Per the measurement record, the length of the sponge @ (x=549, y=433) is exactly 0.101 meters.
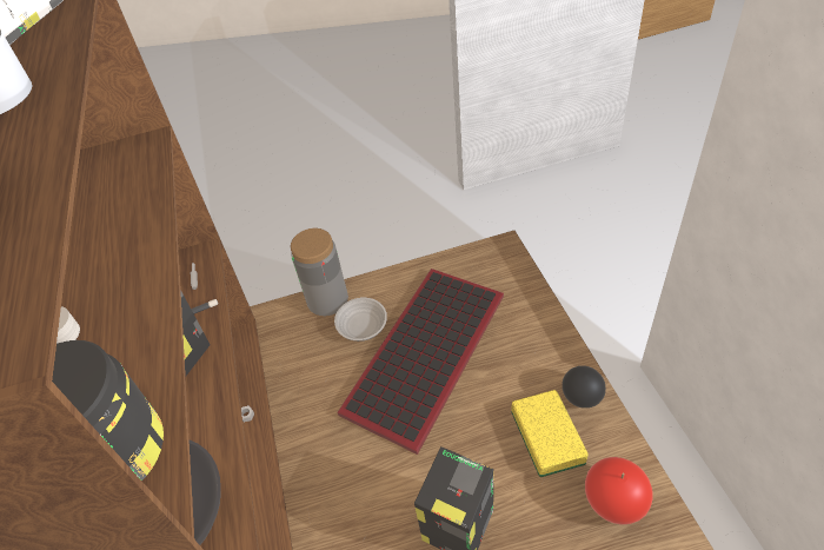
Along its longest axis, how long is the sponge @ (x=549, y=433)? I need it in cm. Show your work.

Actual size = 10.1 cm (your figure)
Answer: 10.1 cm
